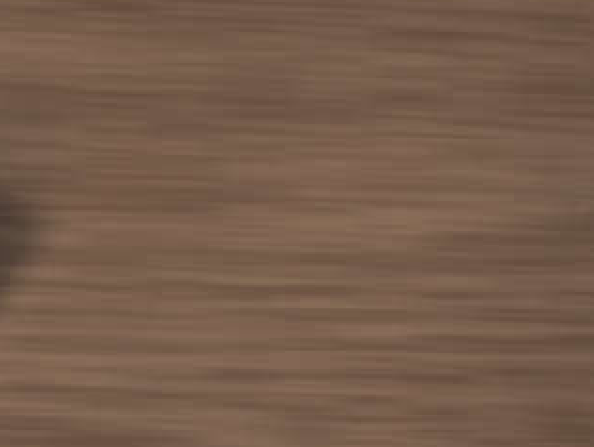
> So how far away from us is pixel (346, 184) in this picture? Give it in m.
0.231 metres.
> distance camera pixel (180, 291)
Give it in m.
0.23 metres.
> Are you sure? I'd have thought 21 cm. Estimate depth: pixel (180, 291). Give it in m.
0.23 metres.
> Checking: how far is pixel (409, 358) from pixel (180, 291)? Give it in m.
0.055 metres.
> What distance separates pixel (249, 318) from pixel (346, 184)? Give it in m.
0.036 metres.
